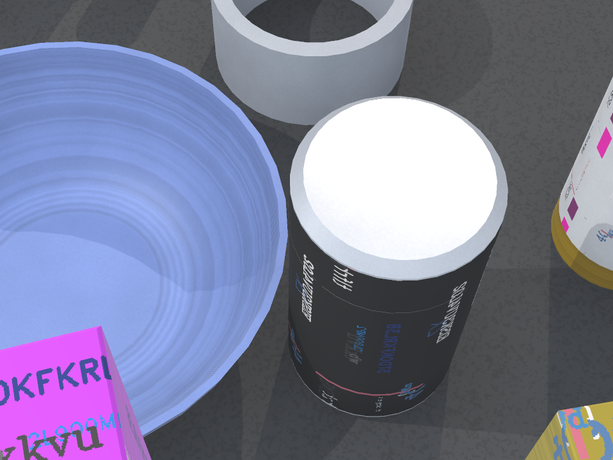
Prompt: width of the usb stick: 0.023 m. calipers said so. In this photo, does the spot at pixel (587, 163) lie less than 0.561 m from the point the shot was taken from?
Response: Yes

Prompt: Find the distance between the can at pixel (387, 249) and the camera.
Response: About 0.283 m

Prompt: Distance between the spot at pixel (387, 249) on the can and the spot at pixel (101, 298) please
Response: About 0.163 m

